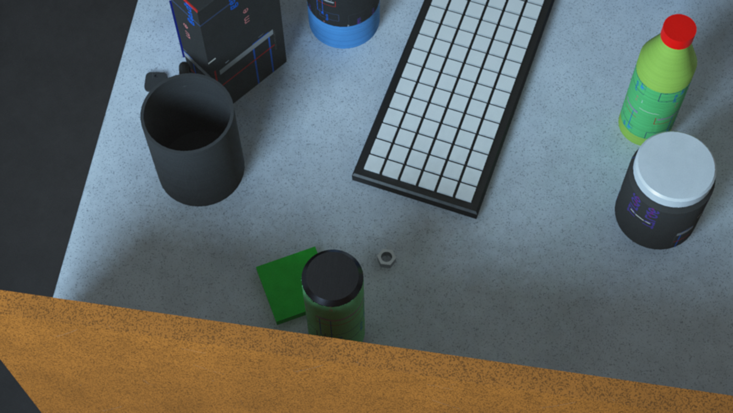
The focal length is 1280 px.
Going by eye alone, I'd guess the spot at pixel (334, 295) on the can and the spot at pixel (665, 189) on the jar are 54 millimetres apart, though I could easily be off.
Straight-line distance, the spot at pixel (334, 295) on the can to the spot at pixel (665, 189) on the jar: 320 millimetres.
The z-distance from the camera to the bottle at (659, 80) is 1190 millimetres.
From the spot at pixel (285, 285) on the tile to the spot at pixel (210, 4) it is 272 millimetres.
